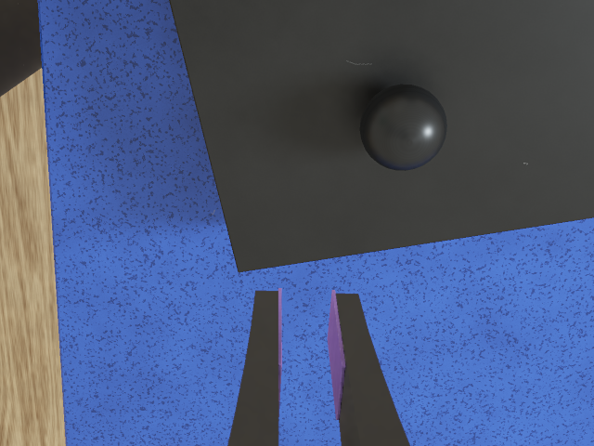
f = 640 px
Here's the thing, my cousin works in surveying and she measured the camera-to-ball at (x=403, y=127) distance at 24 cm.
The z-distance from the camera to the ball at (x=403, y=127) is 24 cm.
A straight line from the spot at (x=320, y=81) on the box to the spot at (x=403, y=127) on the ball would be 4.5 cm long.
